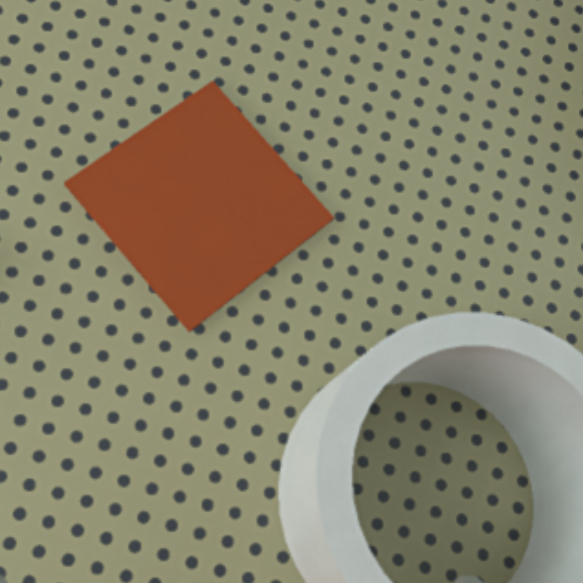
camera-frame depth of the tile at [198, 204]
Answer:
approximately 26.8 cm
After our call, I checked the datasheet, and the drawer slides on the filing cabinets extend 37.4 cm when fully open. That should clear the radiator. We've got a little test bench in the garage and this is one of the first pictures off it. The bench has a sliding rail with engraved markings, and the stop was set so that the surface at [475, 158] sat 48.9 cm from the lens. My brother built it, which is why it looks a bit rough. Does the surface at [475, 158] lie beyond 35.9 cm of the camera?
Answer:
yes
